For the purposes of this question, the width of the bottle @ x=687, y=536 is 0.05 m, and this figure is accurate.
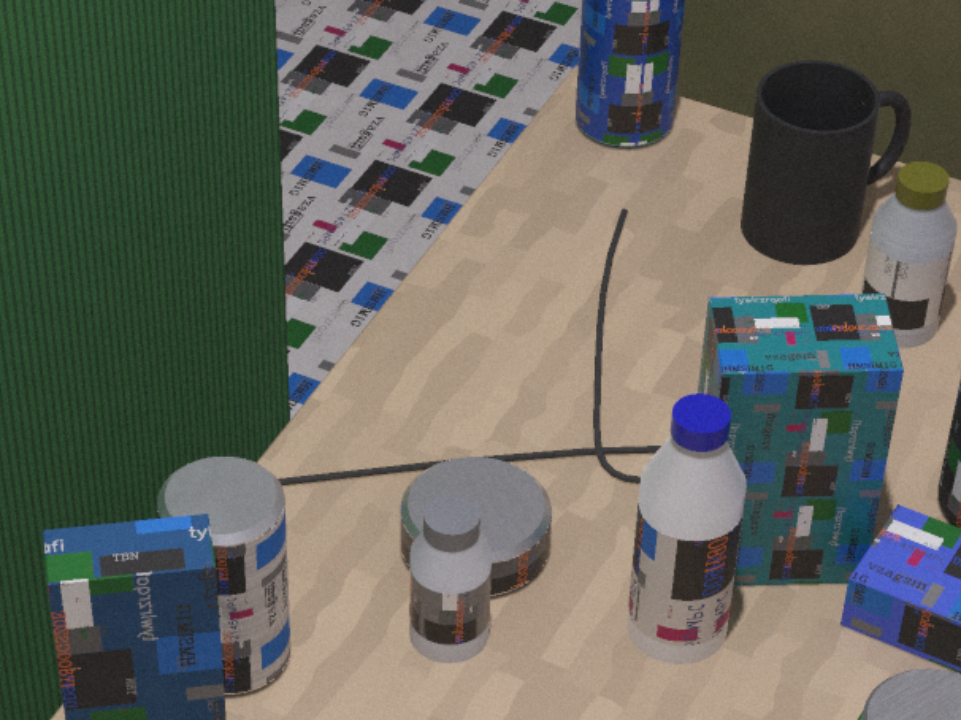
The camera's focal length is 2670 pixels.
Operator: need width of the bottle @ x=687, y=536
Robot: 0.05 m
